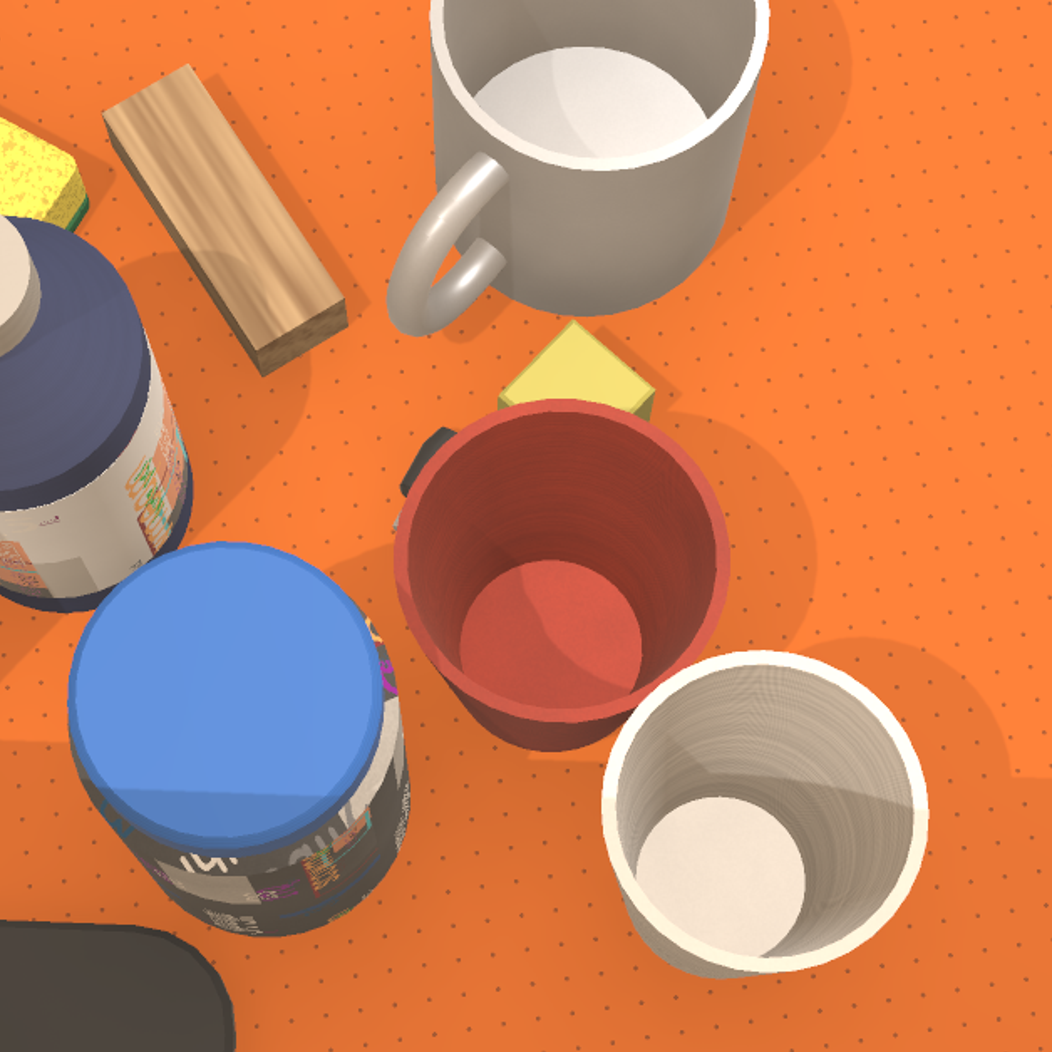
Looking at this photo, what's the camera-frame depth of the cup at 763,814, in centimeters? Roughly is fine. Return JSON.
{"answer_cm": 62}
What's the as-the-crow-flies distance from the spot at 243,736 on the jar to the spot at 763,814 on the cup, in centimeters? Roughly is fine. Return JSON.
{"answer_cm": 17}
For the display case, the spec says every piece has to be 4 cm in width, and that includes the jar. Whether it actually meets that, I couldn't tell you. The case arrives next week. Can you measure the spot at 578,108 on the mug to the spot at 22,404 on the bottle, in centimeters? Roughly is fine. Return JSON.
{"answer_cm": 21}
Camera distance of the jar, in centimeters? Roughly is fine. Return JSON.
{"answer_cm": 51}
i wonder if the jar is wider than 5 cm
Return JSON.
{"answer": true}
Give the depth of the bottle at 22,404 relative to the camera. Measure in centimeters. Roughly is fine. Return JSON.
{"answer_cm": 53}
